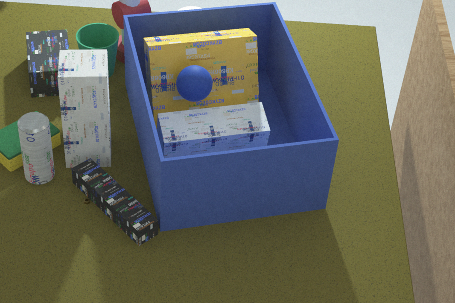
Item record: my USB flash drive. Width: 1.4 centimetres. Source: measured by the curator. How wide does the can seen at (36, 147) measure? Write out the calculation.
Distance: about 156.1 cm
Endpoints: (21, 150), (51, 146)
Apparent size = sqrt((51 - 21)^2 + (150 - 146)^2) = 30 px
Focal length: about 900 px
Physical size = distance * apparent size / focal length = 156.1 * 30 / 900 = 5.2 cm
